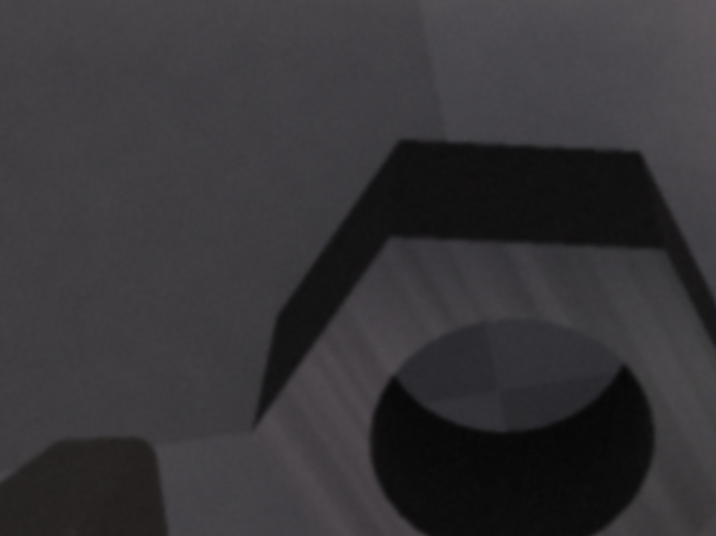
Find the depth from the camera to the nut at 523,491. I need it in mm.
130 millimetres
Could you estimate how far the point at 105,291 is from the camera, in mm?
133 millimetres
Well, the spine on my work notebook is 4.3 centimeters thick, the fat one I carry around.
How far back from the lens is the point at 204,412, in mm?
138 millimetres
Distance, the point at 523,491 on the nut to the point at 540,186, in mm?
26 millimetres
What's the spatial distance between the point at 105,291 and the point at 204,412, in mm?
13 millimetres
